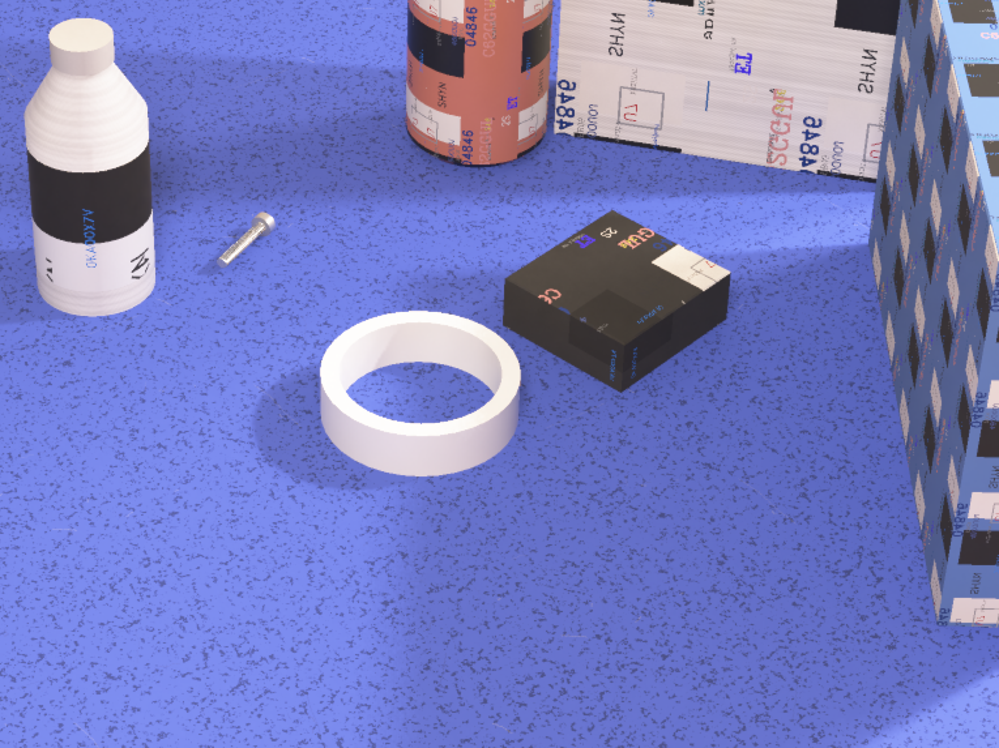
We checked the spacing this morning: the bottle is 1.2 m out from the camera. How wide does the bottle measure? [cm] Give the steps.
Depth = 120.0 cm (as stated)
Endpoints: (28, 170), (148, 163)
Size in the image = sqrt((148 - 28)^2 + (170 - 163)^2) = 120 px
Focal length ≈ 2890 px
Physical size = depth * size in the image / focal length = 120.0 * 120 / 2890 = 5.0 cm
